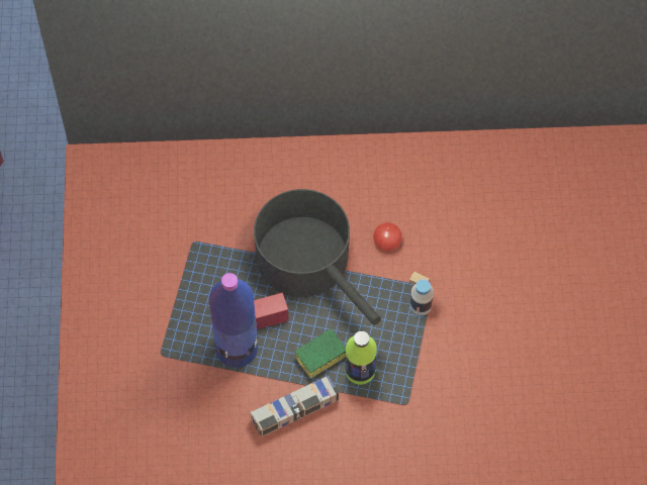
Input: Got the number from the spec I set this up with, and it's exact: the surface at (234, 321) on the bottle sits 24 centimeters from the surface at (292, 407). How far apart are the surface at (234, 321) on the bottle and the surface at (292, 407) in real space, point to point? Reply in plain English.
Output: The straight-line distance between the surface at (234, 321) on the bottle and the surface at (292, 407) is 24 centimeters.
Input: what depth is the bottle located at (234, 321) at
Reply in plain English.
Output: The camera depth at the bottle located at (234, 321) is 352 centimeters.
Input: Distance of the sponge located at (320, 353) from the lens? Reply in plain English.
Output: The sponge located at (320, 353) has a depth from the camera of 369 centimeters.
